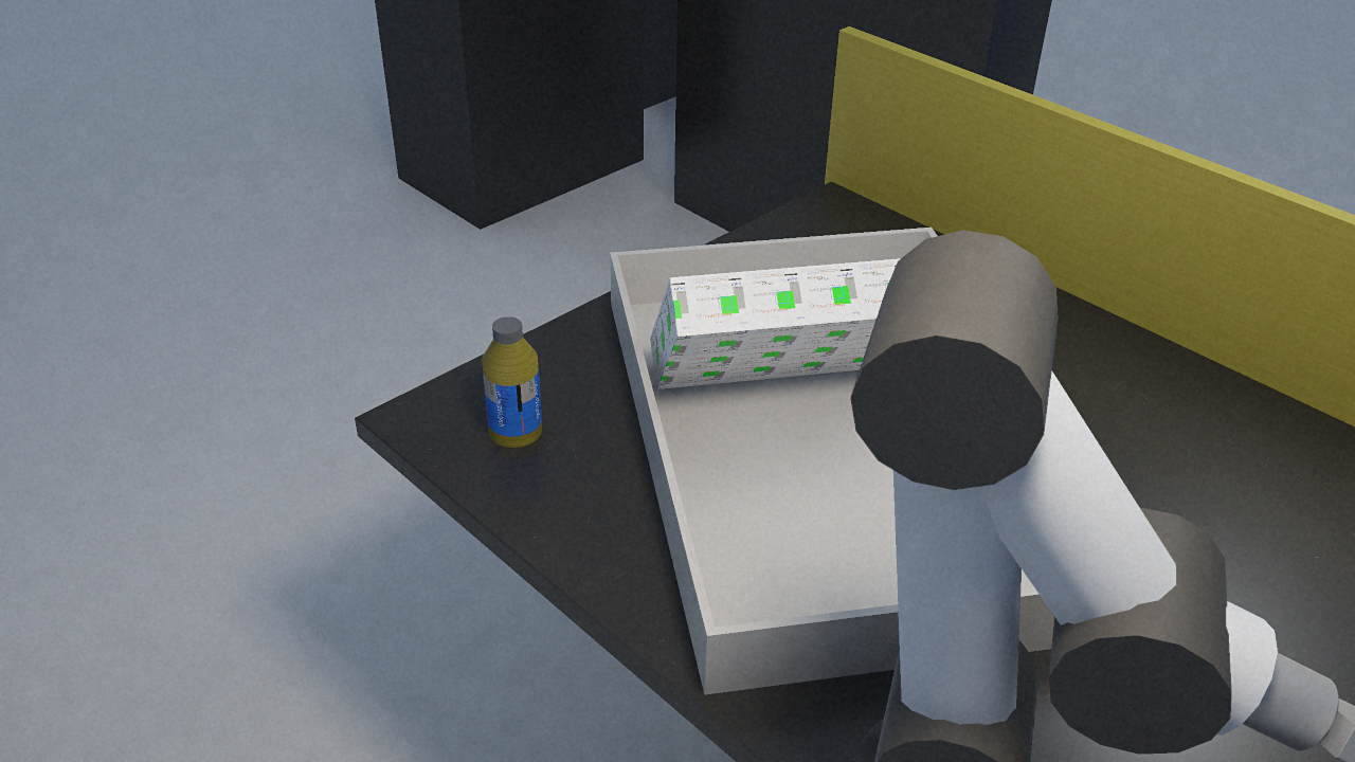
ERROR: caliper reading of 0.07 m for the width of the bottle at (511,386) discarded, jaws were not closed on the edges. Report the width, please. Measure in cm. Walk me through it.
Depth: about 128.1 cm
Opposite edges: (484, 384), (537, 379)
Size in the image = sqrt((537 - 484)^2 + (384 - 379)^2) = 53 px
Focal length: about 1260 px
Real size = depth * size in the image / focal length = 128.1 * 53 / 1260 = 5.4 cm
